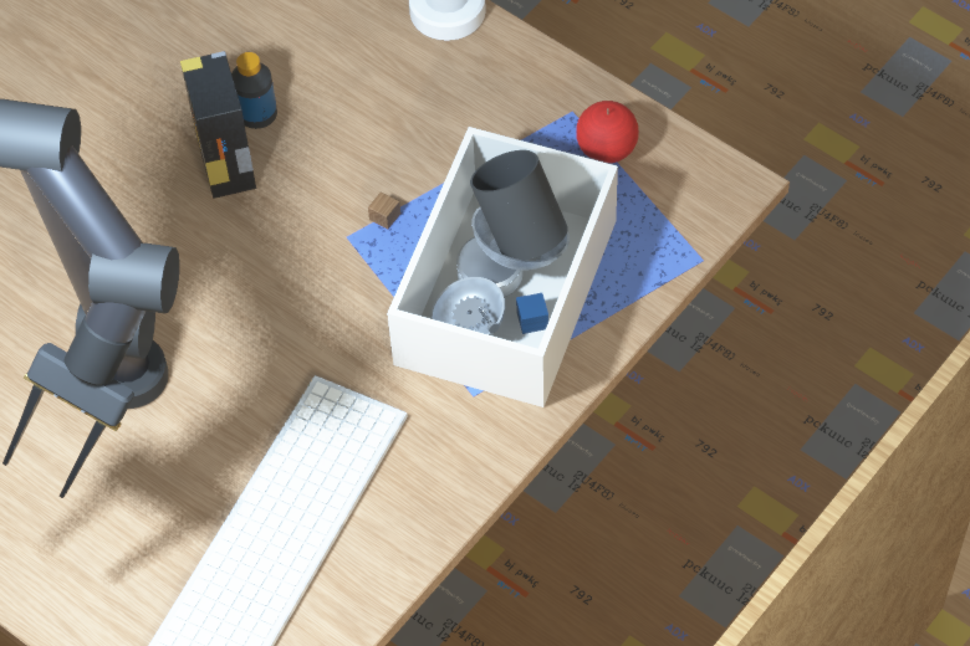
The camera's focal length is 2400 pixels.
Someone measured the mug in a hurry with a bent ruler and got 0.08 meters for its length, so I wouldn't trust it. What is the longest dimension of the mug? ~0.14 meters
